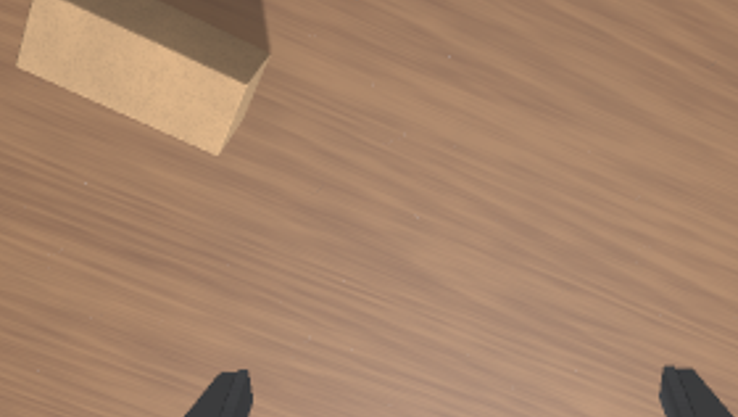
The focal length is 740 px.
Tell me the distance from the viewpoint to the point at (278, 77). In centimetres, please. 47.1
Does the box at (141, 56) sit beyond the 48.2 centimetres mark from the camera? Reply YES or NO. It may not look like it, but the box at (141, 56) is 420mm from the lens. NO
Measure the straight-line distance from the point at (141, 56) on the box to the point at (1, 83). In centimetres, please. 13.7
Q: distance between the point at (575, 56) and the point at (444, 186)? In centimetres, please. 12.3
